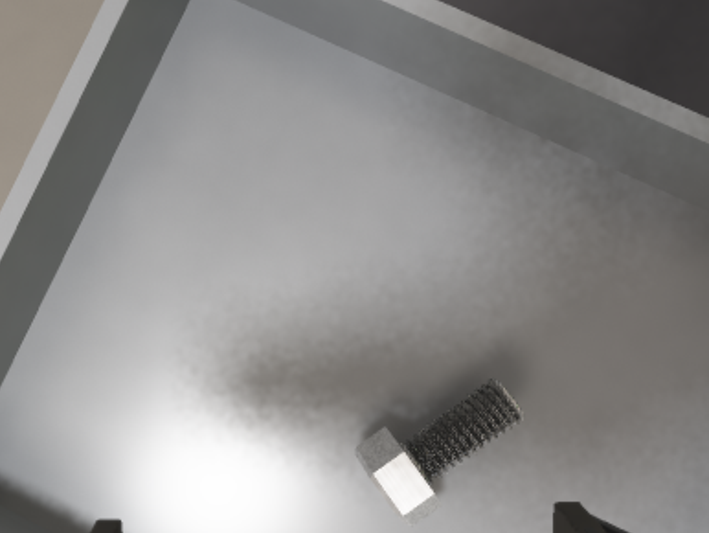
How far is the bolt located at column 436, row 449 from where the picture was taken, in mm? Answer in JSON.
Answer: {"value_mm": 281}
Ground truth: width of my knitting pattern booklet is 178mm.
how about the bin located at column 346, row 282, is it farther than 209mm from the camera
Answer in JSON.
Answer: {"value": true}
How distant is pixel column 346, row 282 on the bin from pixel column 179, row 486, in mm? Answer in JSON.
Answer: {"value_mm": 107}
